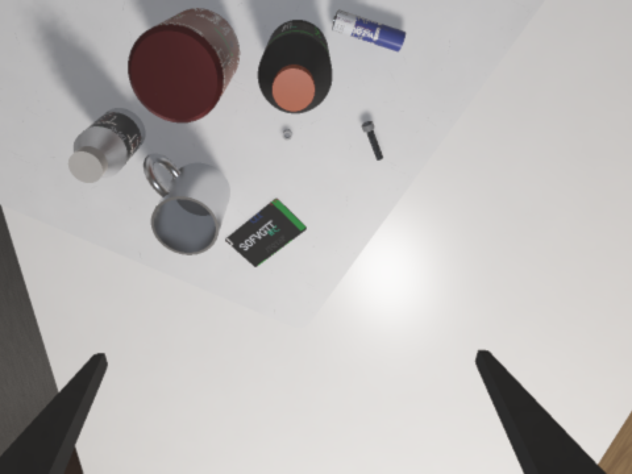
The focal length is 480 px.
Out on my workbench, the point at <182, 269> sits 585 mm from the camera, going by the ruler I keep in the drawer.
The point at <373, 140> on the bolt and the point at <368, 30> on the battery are 106 mm apart.
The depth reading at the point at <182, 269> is 585 mm.
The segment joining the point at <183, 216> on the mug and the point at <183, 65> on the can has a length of 209 mm.
